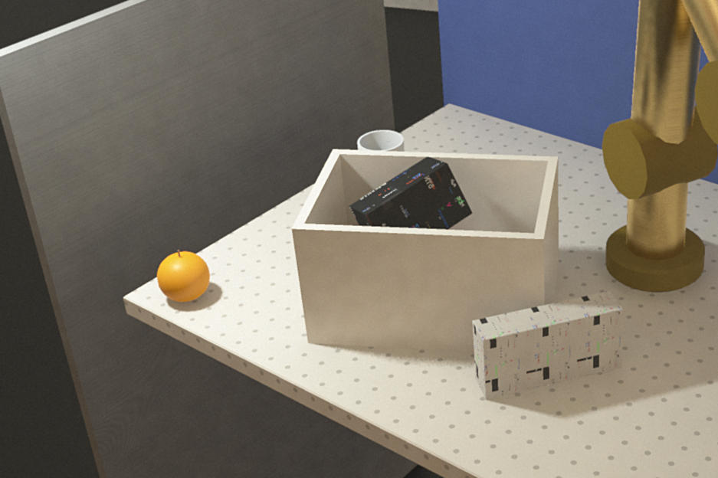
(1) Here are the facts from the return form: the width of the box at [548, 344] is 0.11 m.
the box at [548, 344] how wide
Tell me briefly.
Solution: 0.11 m
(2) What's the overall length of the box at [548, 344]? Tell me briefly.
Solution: It's 0.21 m long.
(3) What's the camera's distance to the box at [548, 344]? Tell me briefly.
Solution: Depth: 1.57 m.
